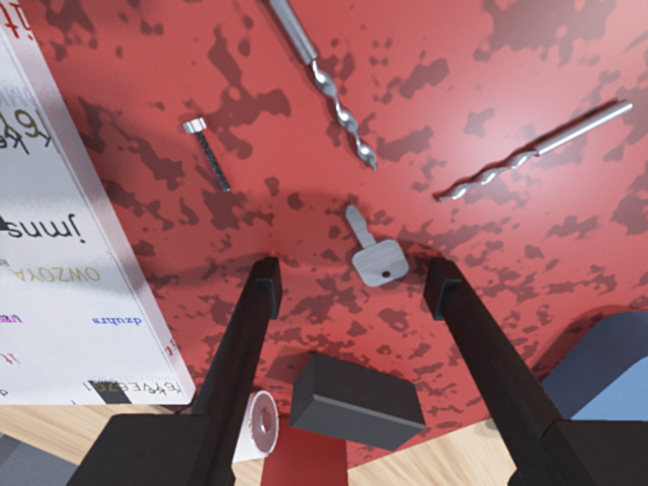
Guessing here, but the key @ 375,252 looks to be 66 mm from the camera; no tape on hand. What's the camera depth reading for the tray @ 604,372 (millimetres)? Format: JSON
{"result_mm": 133}

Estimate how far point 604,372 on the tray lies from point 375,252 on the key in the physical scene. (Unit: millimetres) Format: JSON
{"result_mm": 132}

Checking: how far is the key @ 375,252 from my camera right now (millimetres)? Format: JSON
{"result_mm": 114}

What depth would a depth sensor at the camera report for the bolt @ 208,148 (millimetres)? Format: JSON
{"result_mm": 92}

